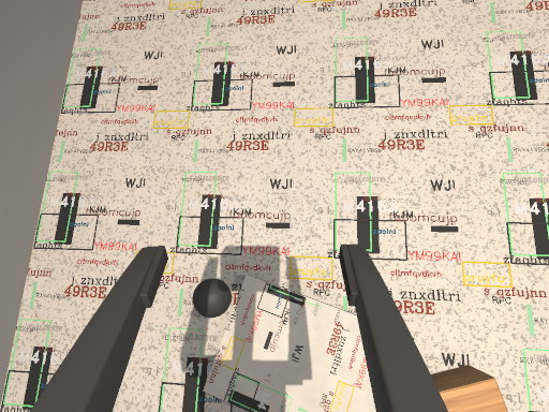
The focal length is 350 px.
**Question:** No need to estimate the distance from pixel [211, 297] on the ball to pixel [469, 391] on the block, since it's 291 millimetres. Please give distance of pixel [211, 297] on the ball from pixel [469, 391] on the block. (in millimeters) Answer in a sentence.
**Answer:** A straight line from pixel [211, 297] on the ball to pixel [469, 391] on the block would be 291 mm long.

